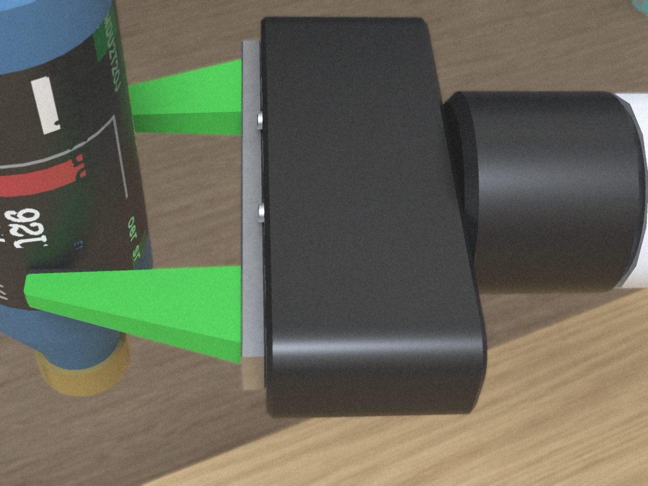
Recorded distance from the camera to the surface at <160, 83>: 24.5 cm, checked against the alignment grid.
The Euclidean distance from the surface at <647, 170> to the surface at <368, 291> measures 6.9 cm.
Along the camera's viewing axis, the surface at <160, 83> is 24.5 cm out.
